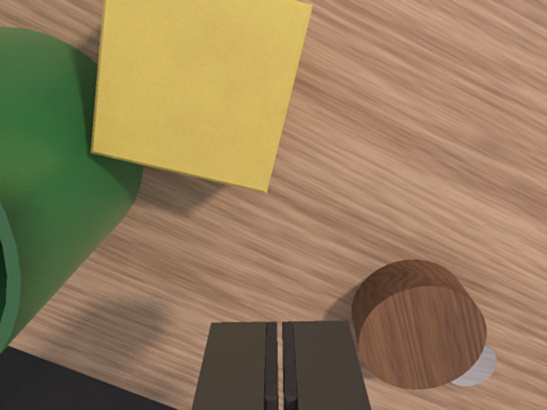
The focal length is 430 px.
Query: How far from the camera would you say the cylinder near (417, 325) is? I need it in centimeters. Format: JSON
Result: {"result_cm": 17}
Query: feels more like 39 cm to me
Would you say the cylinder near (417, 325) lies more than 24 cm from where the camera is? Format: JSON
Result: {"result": false}
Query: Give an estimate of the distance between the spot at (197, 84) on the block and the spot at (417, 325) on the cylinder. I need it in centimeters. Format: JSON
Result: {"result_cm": 13}
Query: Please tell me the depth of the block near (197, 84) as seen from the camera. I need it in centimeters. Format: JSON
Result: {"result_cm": 11}
